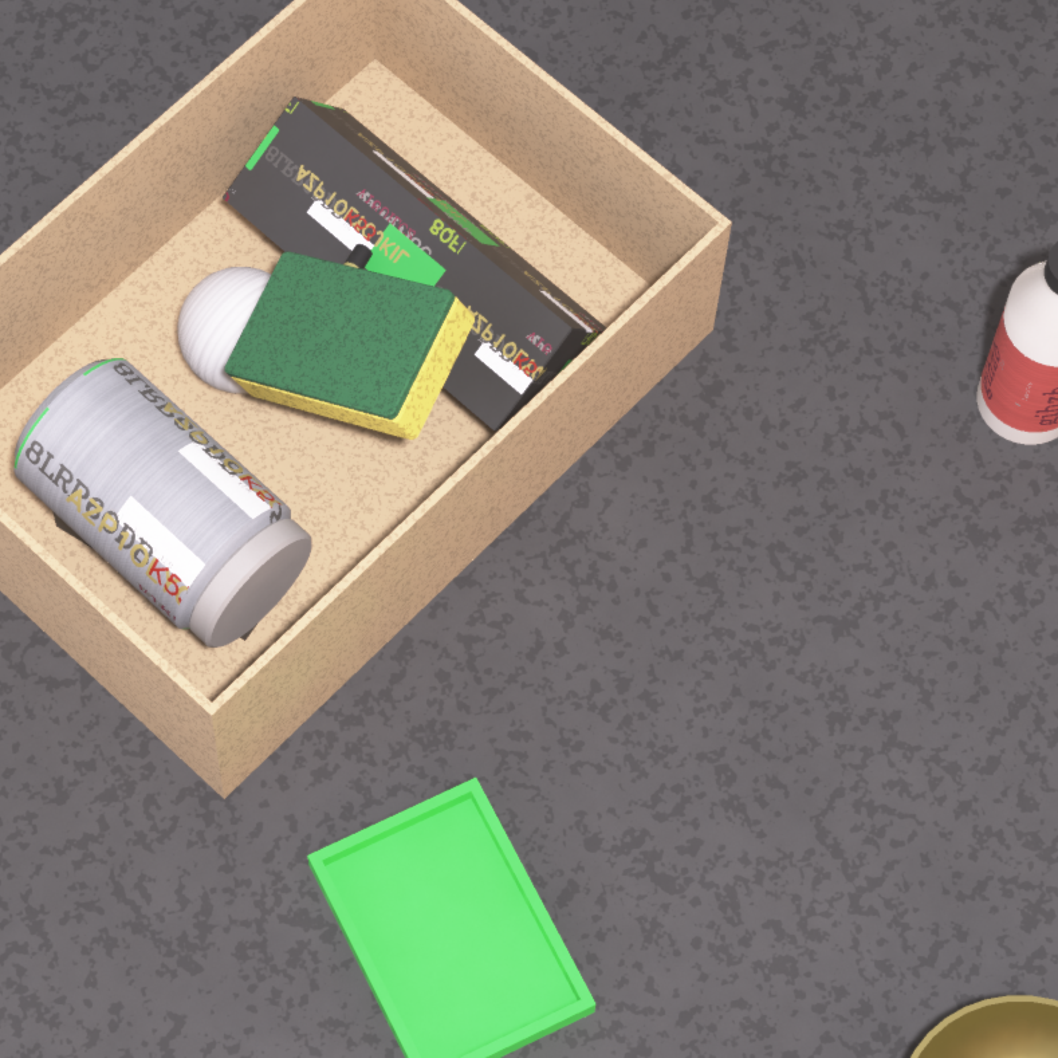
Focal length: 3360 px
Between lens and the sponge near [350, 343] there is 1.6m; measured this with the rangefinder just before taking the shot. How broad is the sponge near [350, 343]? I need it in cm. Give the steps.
Depth ≈ 160.0 cm (your figure)
Opposite edges: (329, 416), (369, 271)
Apparent size = √((369 - 329)² + (416 - 271)²) = 150 px
Physical size = depth × apparent size / focal length = 160.0 × 150 / 3360 = 7.1 cm
